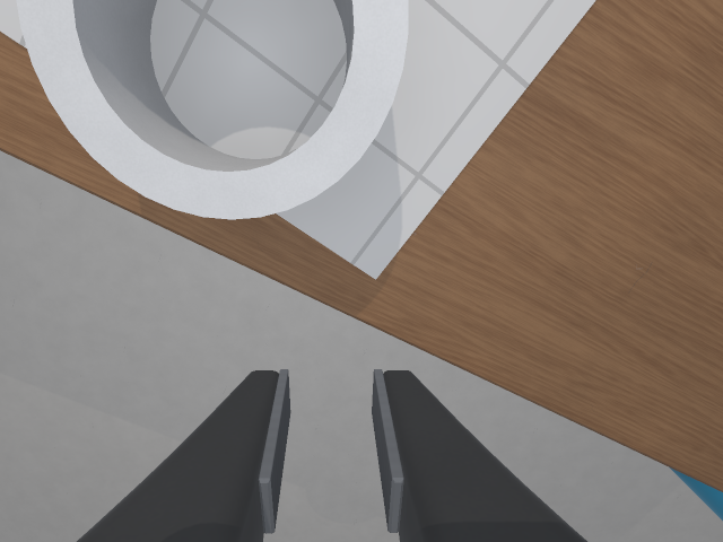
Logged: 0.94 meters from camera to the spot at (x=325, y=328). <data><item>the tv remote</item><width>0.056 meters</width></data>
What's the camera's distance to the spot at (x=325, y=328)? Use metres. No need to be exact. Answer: 0.94 meters.
